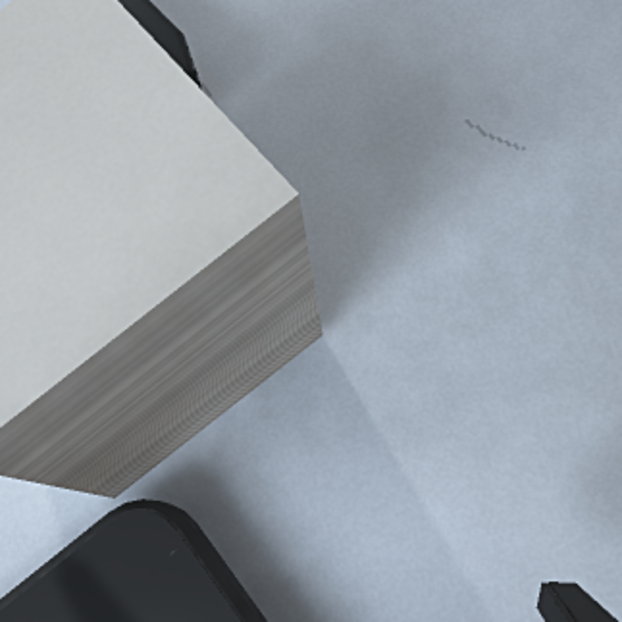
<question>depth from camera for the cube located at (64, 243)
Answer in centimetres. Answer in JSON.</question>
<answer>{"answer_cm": 6.8}</answer>
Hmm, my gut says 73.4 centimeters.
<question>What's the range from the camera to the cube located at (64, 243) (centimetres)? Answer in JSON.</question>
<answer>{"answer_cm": 6.8}</answer>
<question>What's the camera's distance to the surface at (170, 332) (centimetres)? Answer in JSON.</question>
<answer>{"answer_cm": 7.1}</answer>
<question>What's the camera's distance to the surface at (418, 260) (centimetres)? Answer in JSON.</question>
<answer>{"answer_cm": 11.4}</answer>
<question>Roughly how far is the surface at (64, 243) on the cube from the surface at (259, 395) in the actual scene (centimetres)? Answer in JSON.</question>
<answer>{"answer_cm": 4.8}</answer>
